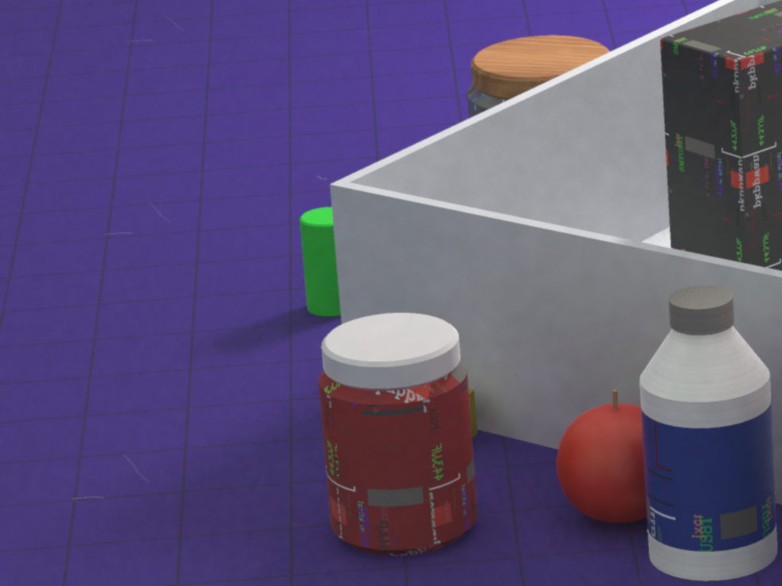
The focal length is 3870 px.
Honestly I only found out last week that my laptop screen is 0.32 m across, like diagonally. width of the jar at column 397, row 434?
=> 0.07 m.
